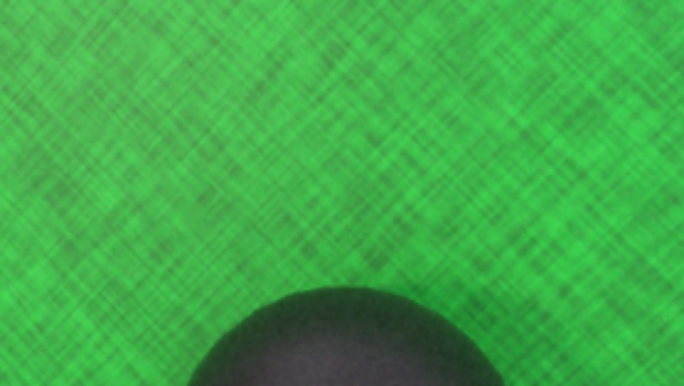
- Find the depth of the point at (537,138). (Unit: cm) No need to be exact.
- 22 cm.
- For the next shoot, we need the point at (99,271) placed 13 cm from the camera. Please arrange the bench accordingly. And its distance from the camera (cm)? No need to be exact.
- 24 cm.
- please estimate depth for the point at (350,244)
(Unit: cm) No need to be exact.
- 23 cm.
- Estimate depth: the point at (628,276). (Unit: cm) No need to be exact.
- 22 cm.
